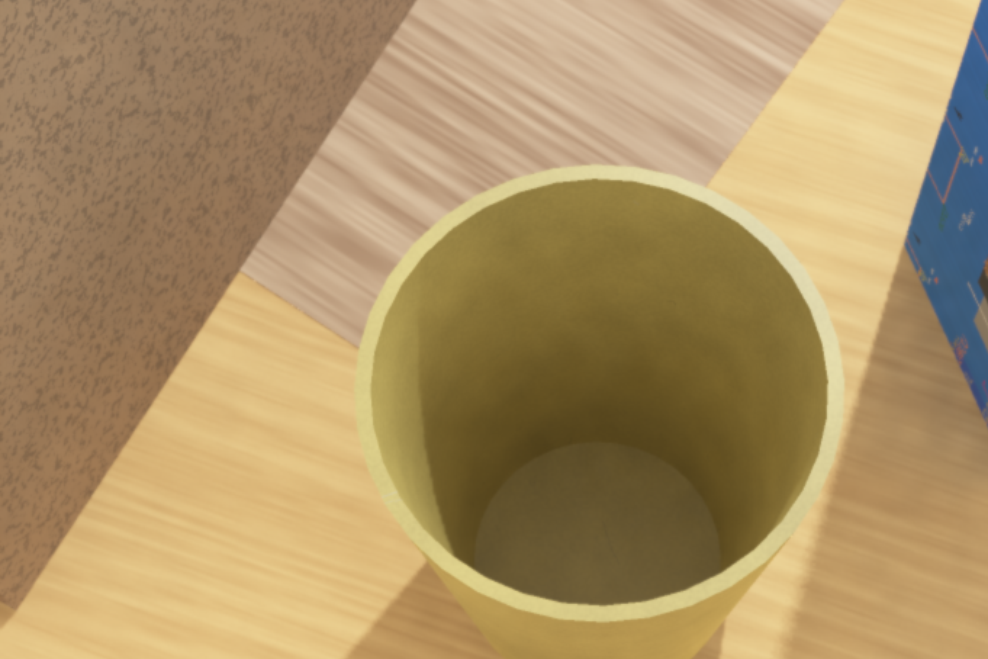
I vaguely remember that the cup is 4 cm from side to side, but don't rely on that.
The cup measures 9 cm across.
